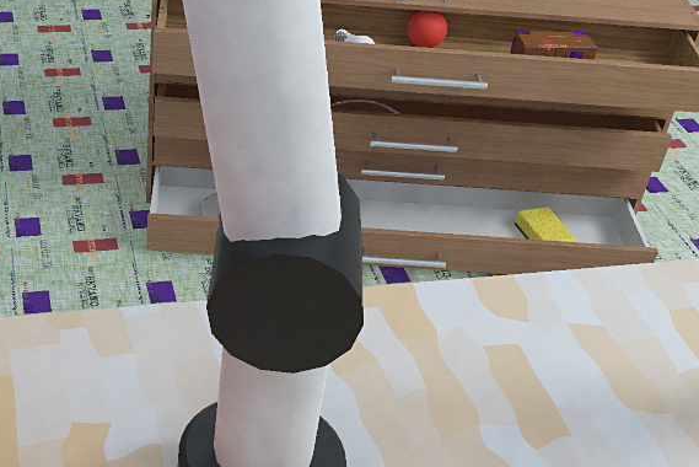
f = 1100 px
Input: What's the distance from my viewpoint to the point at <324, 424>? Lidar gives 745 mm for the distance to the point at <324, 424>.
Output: I'll go with the given 745 mm.
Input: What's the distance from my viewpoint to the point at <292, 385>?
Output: The depth is 642 mm.
